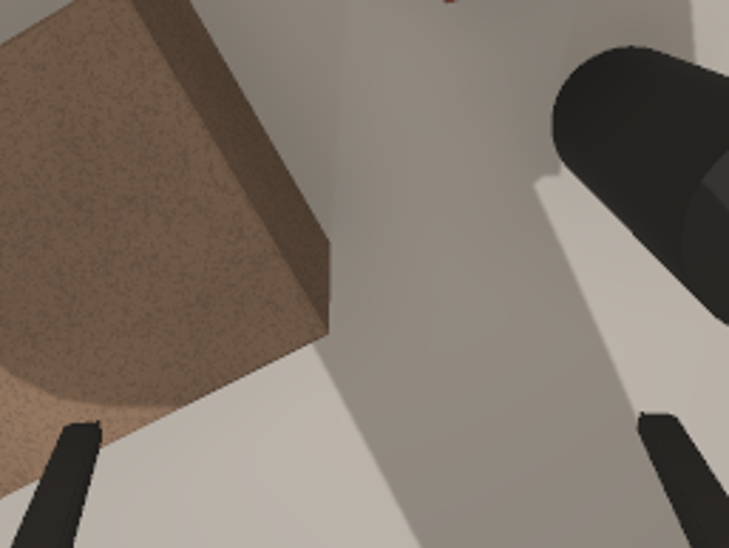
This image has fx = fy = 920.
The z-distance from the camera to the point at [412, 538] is 26 cm.
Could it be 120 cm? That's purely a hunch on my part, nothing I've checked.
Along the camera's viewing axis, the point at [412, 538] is 26 cm out.
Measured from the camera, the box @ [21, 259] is 17 cm away.
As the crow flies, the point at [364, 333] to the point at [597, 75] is 9 cm.
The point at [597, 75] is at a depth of 20 cm.
